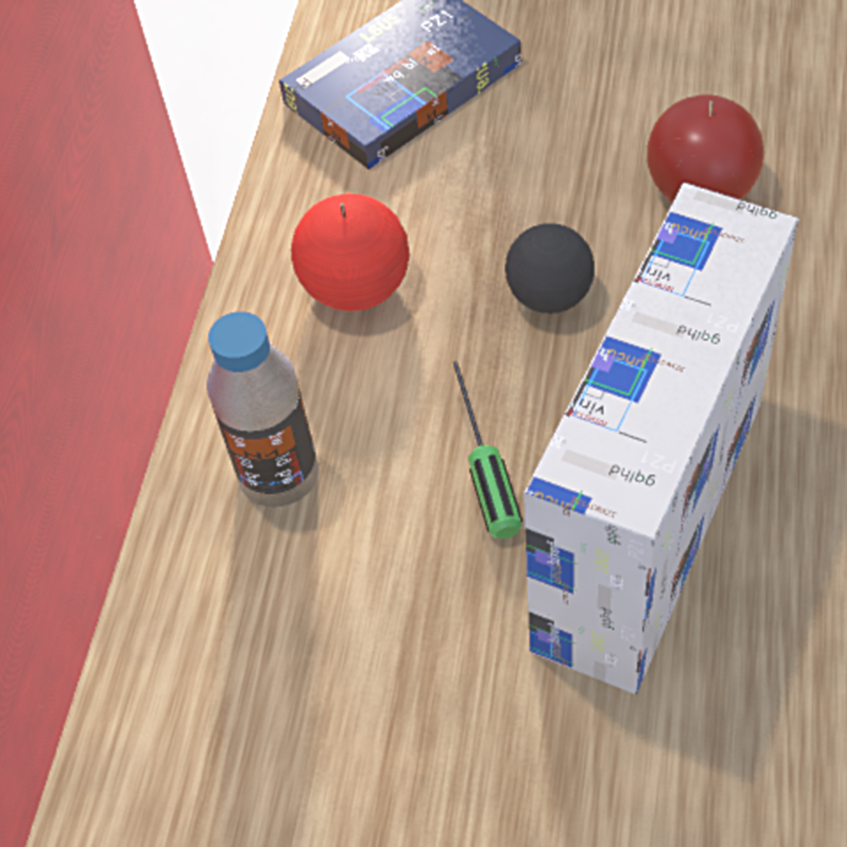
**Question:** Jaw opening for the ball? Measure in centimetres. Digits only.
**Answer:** 5.4

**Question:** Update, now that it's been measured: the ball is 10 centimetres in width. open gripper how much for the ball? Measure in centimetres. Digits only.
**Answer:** 10

